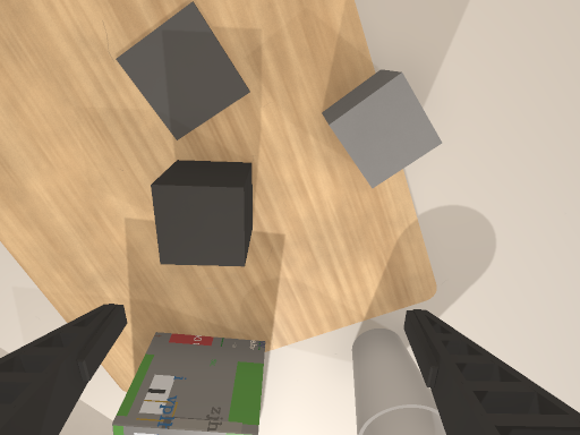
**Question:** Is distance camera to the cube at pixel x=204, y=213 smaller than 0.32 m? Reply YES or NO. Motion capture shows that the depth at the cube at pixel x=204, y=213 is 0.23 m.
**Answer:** YES

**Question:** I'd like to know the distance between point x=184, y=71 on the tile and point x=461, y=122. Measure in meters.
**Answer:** about 0.206 m

